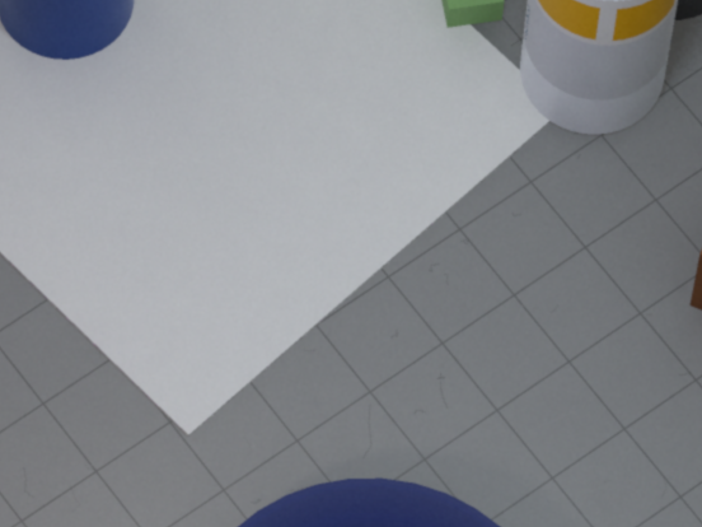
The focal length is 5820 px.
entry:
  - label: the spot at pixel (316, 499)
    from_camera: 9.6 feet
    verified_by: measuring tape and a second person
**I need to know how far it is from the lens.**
9.6 feet

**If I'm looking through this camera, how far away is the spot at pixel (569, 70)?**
9.8 feet

